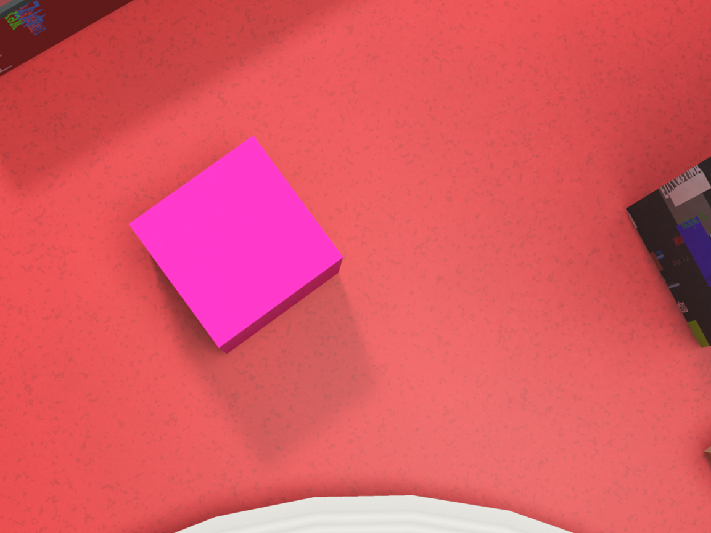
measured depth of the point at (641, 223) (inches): 12.8
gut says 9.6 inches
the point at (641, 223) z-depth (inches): 12.8
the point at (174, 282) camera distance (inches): 11.5
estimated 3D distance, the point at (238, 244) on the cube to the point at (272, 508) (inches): 2.4
